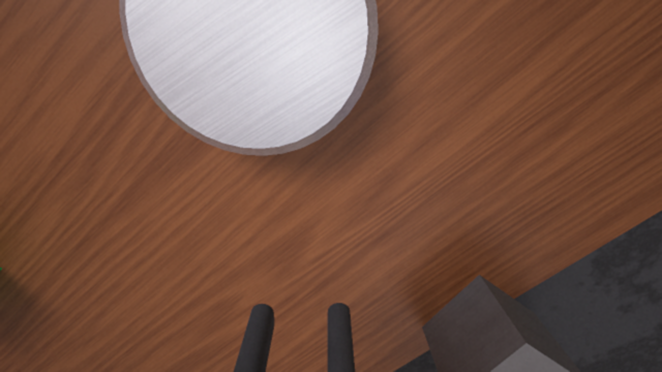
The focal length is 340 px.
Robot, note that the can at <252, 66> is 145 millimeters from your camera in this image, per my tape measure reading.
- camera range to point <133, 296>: 245 millimeters.
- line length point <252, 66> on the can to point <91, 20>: 102 millimeters.
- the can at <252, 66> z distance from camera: 145 millimeters.
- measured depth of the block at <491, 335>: 209 millimeters.
